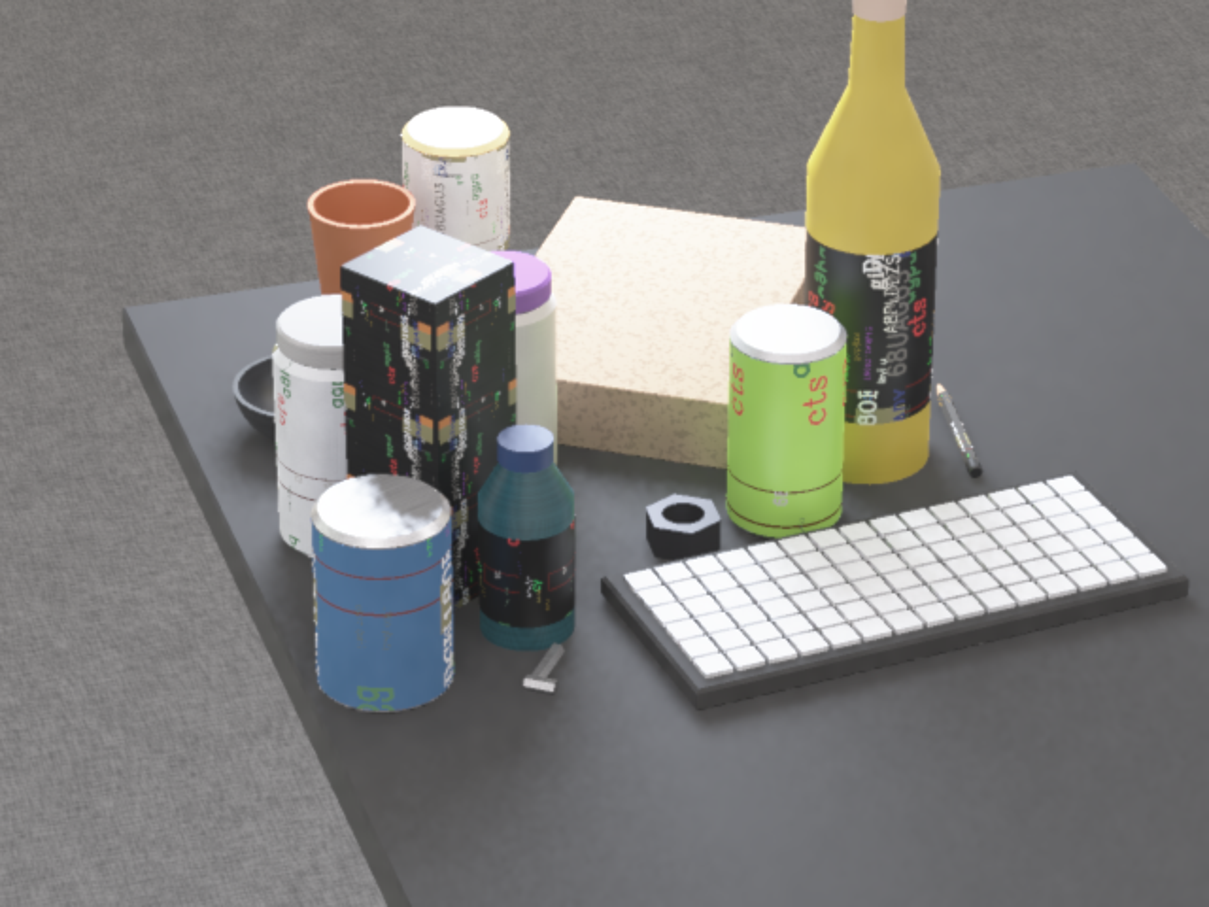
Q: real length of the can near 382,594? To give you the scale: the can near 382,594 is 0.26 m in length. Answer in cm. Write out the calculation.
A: True size = 26.0 cm (your figure)
So the length is 26.0 cm.
